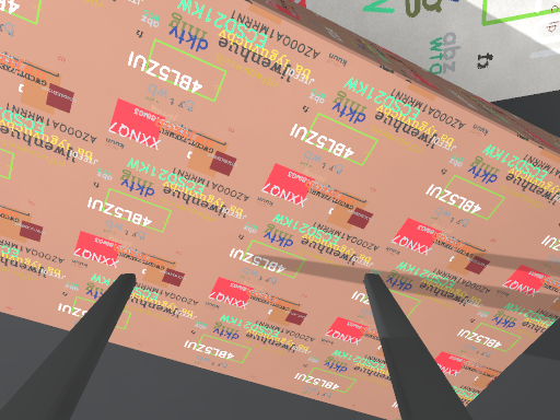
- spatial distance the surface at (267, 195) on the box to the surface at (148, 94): 4.9 centimeters
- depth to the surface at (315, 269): 16.6 centimeters
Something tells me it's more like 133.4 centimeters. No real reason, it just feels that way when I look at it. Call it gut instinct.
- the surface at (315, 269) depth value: 16.6 centimeters
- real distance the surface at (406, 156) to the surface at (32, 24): 11.6 centimeters
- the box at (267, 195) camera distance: 14.9 centimeters
